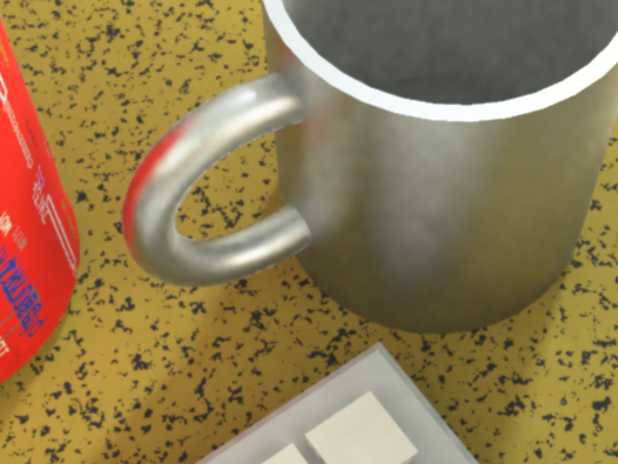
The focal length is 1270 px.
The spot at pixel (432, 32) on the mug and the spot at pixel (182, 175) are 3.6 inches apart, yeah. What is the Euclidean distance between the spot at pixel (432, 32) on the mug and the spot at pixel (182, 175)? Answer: The answer is 3.6 inches.
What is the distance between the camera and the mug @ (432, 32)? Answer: The camera is 11.3 inches from the mug @ (432, 32).
